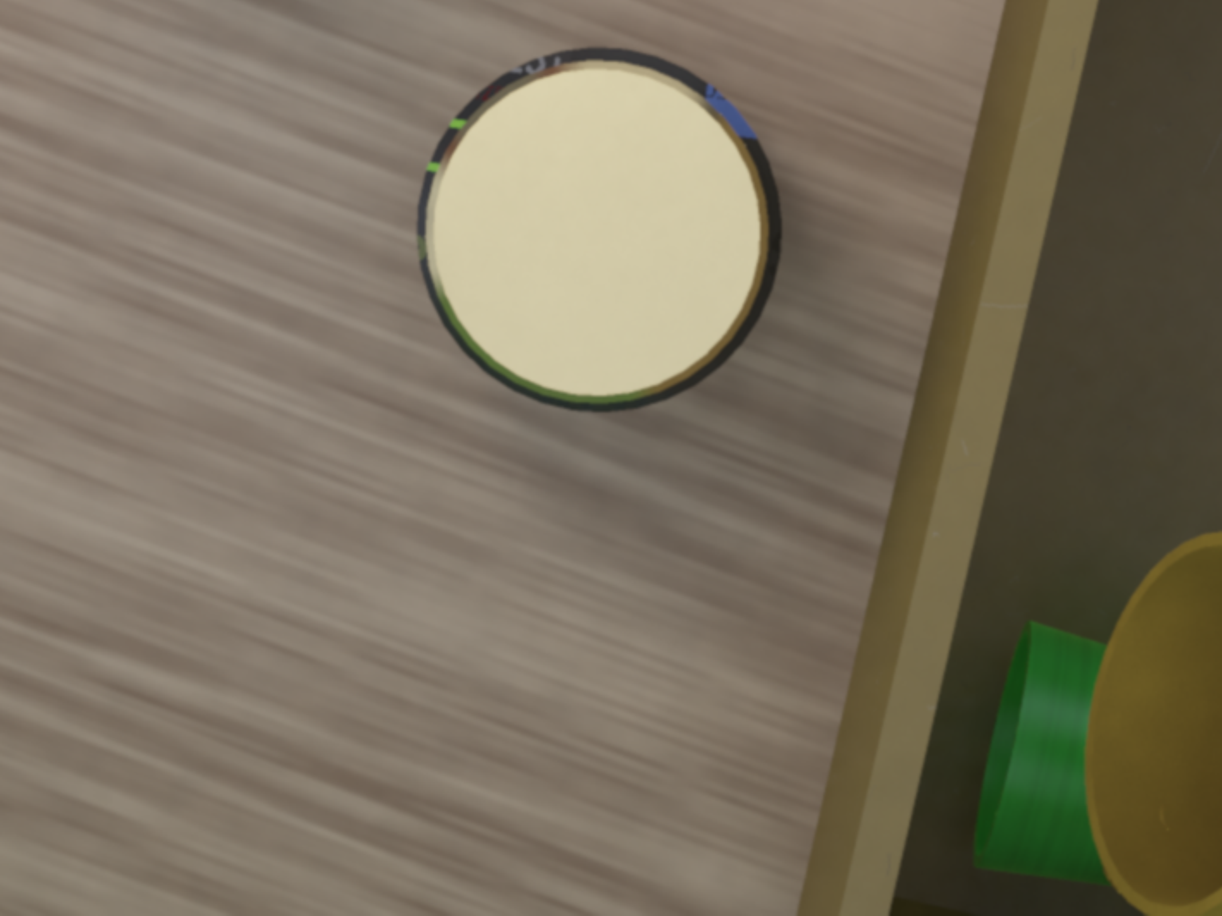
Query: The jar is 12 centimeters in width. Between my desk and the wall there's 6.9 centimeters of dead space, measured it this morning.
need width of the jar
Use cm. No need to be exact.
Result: 12 centimeters
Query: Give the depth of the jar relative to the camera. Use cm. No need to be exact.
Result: 139 centimeters
